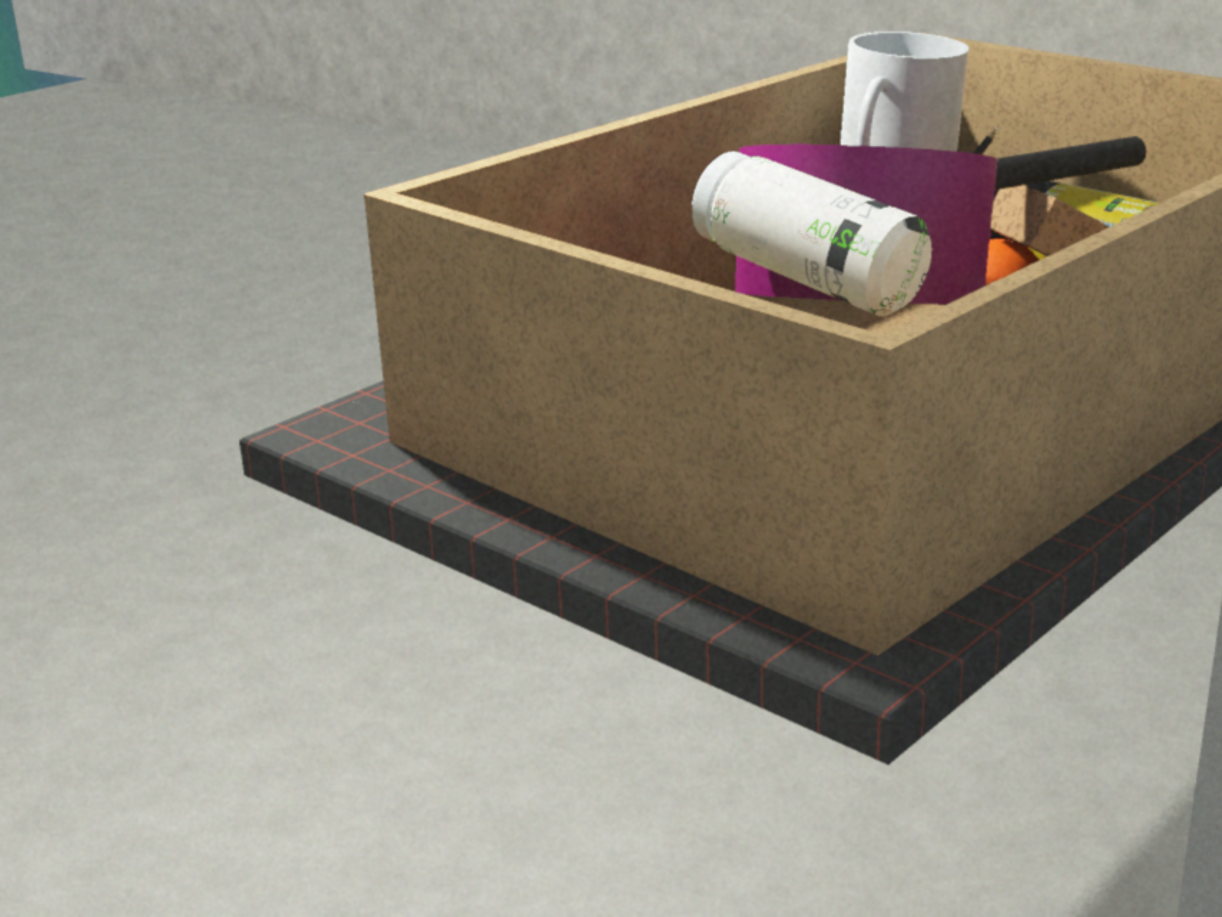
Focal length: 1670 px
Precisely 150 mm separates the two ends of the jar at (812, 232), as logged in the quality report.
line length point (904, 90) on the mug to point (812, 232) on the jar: 315 mm
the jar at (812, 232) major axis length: 150 mm
